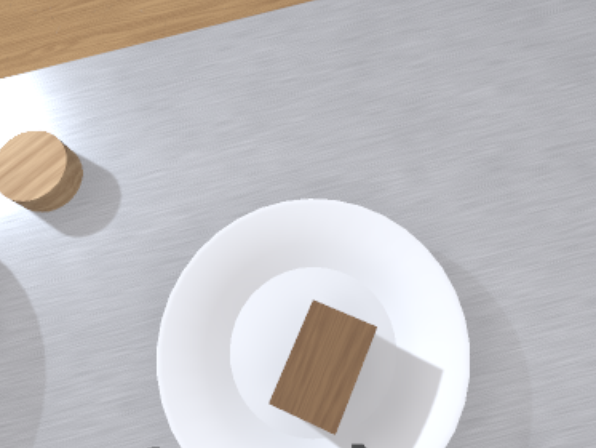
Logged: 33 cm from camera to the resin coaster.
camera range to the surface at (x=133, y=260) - 32.3 cm
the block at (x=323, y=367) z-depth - 26 cm
